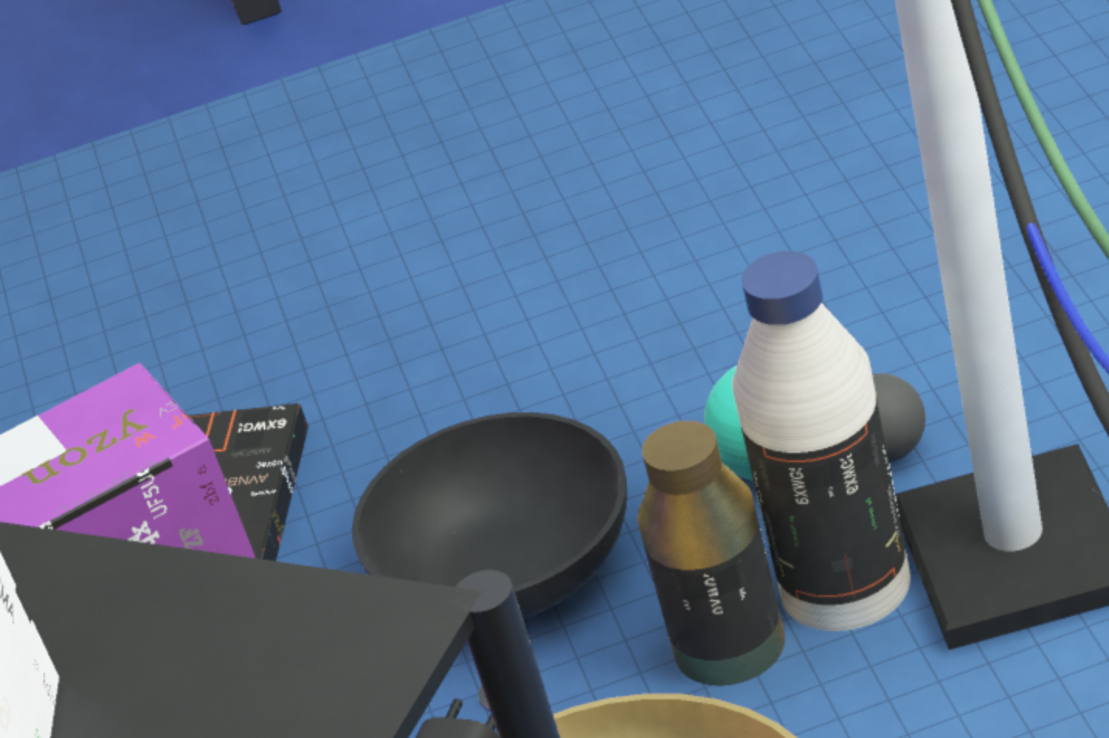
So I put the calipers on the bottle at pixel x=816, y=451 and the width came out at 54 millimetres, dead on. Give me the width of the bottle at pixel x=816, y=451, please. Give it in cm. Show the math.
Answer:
True span = 5.4 cm (as stated)
Answer: 5.4 cm
